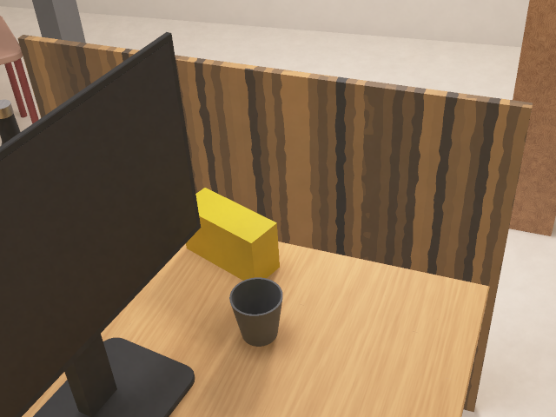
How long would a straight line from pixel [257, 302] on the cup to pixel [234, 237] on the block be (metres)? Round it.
approximately 0.11 m
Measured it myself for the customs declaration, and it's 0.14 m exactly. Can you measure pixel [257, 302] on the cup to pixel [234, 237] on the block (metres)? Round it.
0.14 m
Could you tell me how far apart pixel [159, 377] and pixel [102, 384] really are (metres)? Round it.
approximately 0.11 m
